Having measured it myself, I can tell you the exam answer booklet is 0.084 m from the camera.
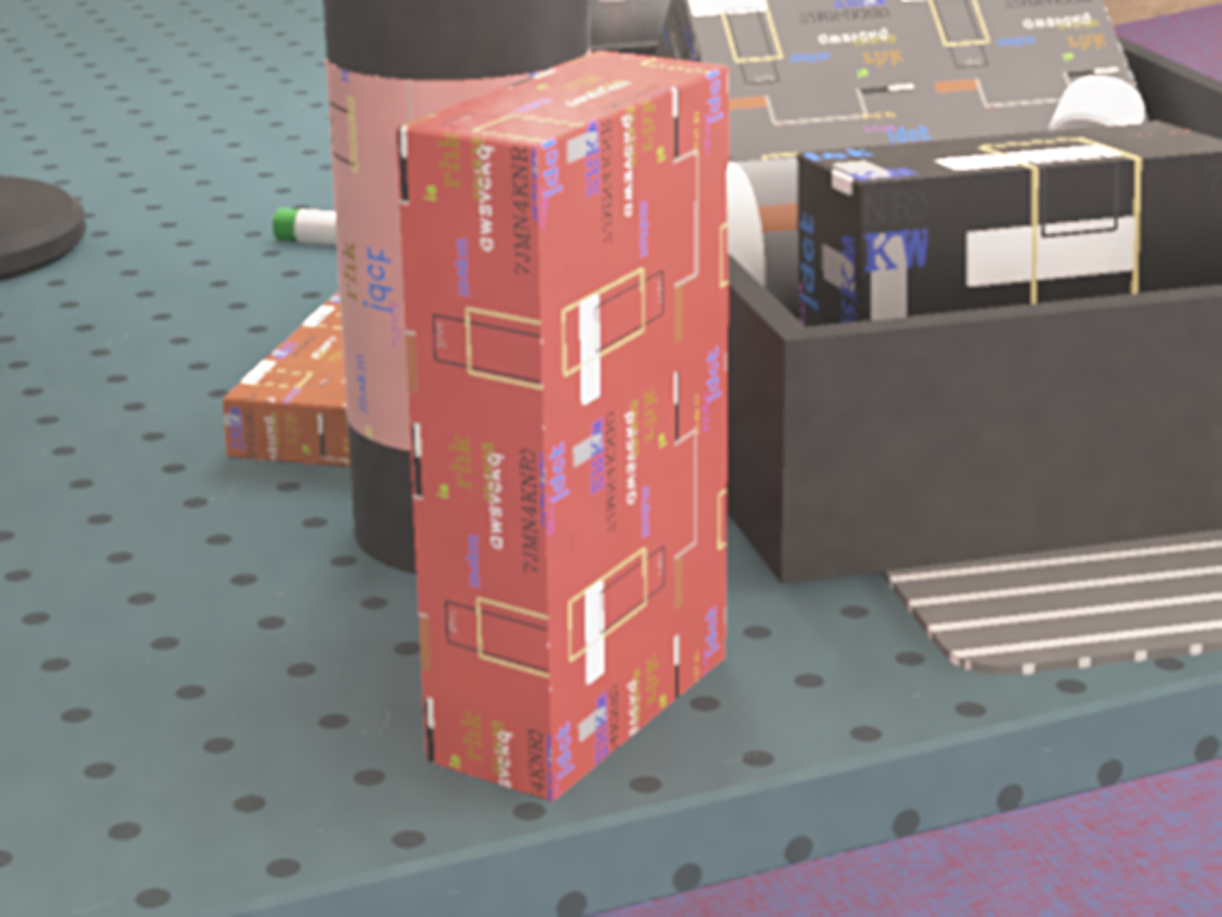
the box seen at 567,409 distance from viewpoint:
0.522 m
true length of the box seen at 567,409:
0.178 m
